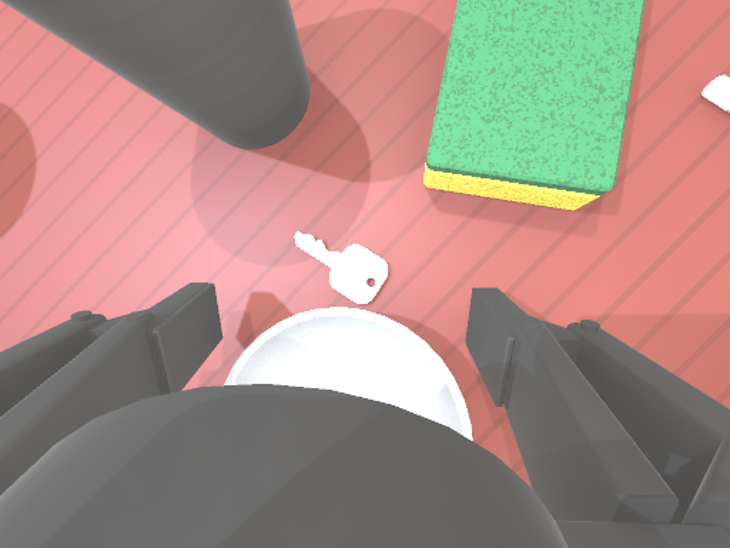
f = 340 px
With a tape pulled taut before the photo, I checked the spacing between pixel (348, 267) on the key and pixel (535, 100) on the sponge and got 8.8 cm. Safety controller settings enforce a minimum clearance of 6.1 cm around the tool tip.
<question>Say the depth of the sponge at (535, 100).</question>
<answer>11.3 cm</answer>
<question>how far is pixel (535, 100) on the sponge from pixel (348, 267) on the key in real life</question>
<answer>8.8 cm</answer>
